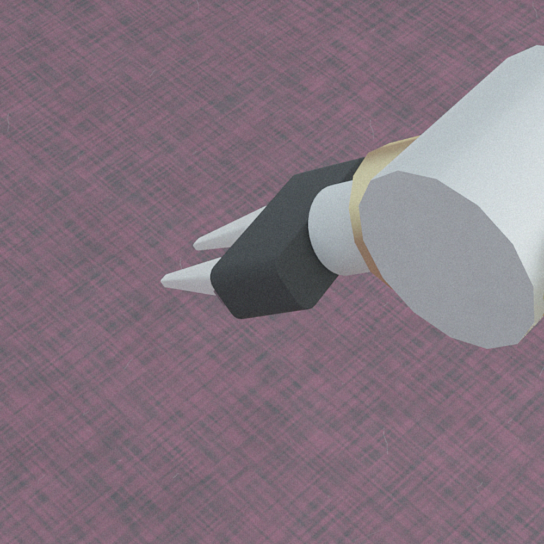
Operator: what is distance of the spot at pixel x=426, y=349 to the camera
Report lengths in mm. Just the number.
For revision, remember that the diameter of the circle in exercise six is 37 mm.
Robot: 1271
